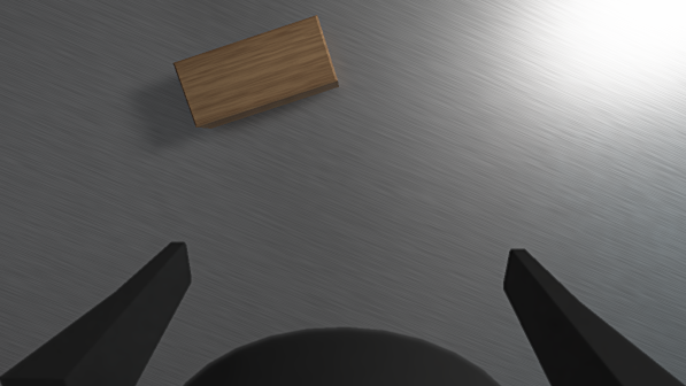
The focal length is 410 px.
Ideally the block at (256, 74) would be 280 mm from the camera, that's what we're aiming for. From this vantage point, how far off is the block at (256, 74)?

approximately 217 mm

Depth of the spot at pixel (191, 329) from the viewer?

approximately 264 mm

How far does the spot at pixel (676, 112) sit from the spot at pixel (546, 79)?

approximately 81 mm

